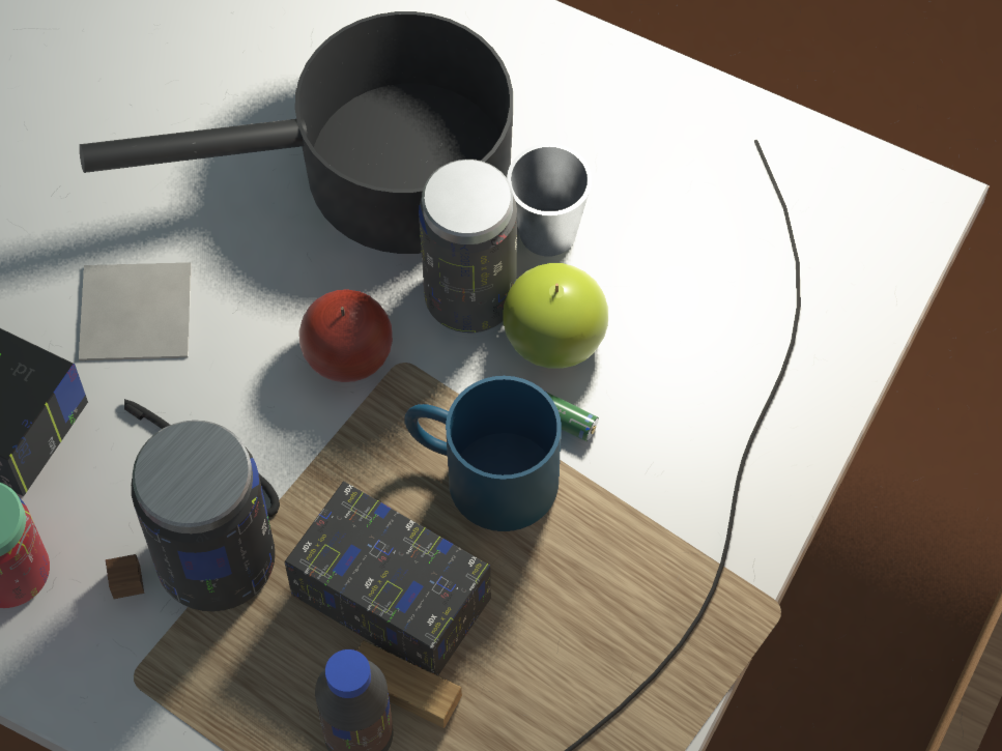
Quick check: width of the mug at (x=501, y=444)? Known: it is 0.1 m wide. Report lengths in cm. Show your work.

Real span ~ 10.0 cm (given)
So the width is 10.0 cm.
